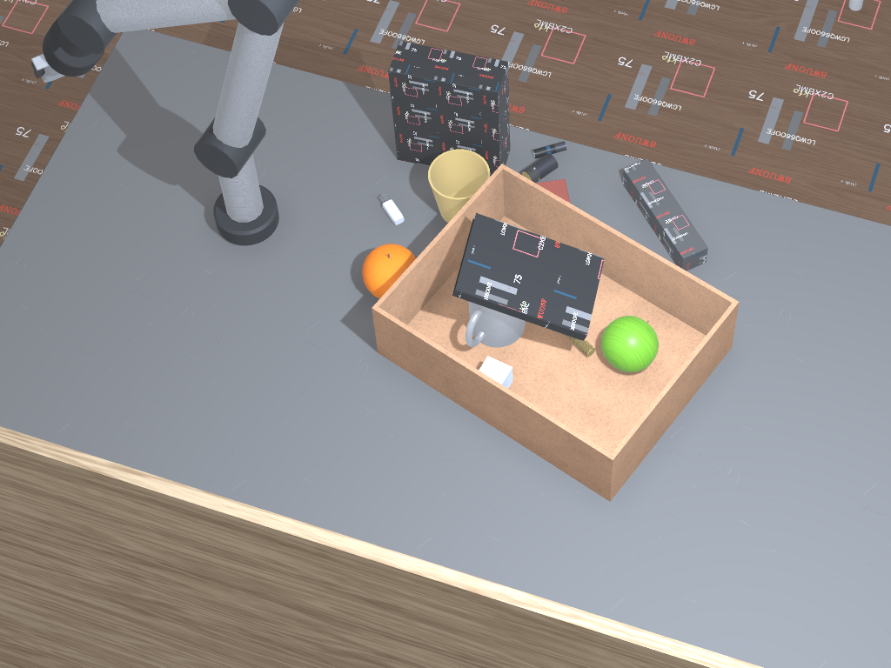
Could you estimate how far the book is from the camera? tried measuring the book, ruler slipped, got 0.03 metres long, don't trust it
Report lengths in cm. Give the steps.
Actual size ≈ 19.0 cm
Opposite edges: (464, 254), (594, 299)
Size in pixels = √((594 - 464)² + (299 - 254)²) = 138 px
Focal length ≈ 2000 px
Depth = focal length × actual size / size in pixels = 2000 × 19.0 / 138 = 275.4 cm
